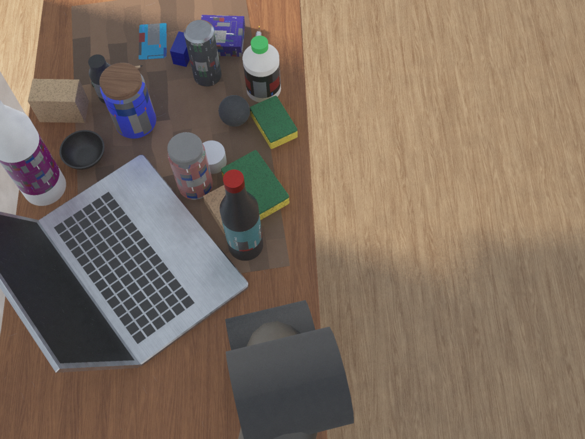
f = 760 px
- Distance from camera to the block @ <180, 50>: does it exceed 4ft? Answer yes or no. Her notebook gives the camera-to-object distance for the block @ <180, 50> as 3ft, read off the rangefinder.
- no
